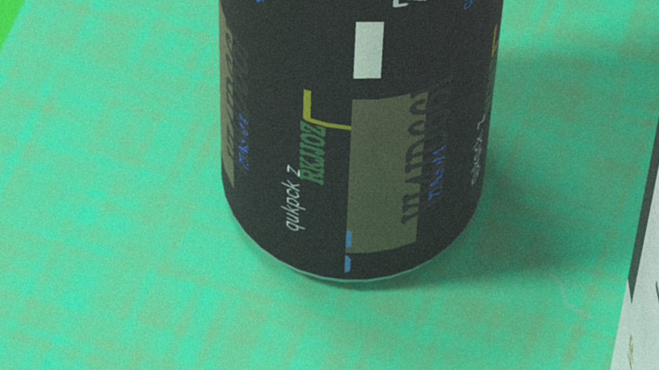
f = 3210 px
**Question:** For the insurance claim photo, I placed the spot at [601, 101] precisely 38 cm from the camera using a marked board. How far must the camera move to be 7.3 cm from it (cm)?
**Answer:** 30.7 cm

